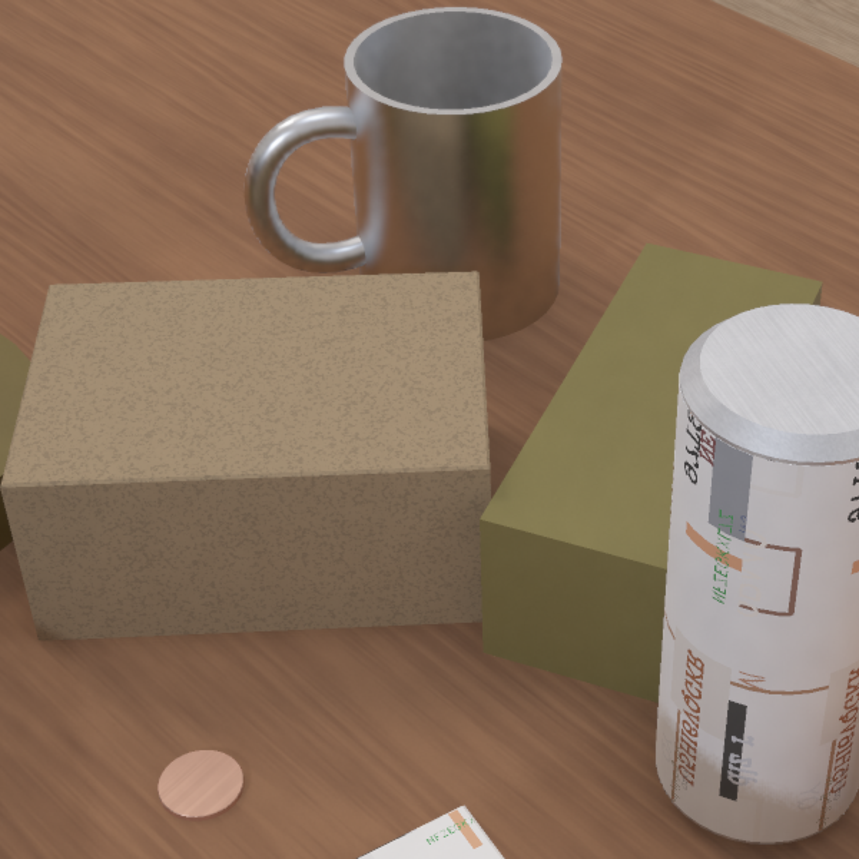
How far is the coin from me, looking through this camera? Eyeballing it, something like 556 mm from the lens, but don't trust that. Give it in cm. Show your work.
Real span ≈ 2.1 cm
Endpoints: (159, 793), (242, 777)
Apparent span = √((242 − 159)² + (793 − 777)²) = 85 px
Focal length ≈ 1860 px
Depth = focal length × real span ÷ apparent span = 1860 × 2.1 ÷ 85 = 46.0 cm
